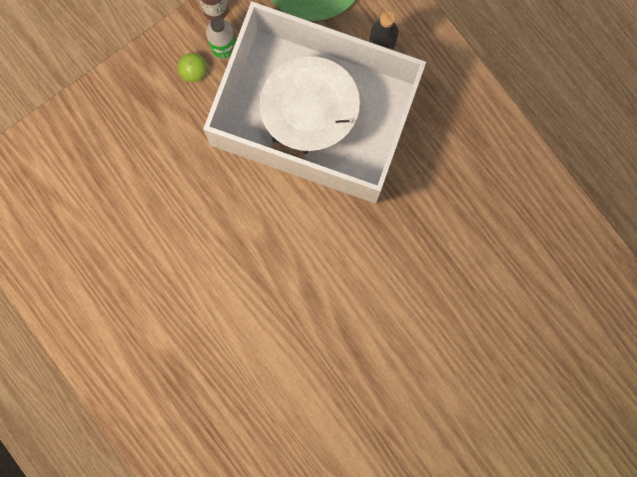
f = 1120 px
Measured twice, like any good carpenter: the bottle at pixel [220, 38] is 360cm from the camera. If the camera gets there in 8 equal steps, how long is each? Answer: 45cm
